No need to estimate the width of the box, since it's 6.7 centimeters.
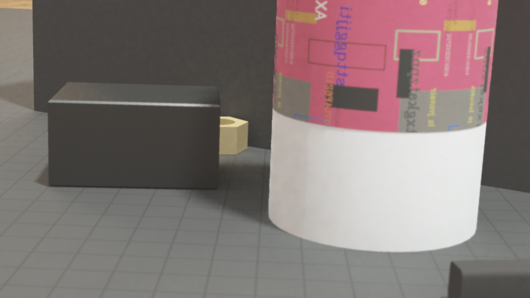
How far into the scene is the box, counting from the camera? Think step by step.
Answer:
Real size: about 6.7 cm (from the question)
Endpoints: (48, 134), (219, 137)
Apparent size = sqrt((219 - 48)^2 + (137 - 134)^2) = 171 px
Focal length: about 890 px
Depth = focal length * real size / apparent size = 890 * 6.7 / 171 = 34.9 cm
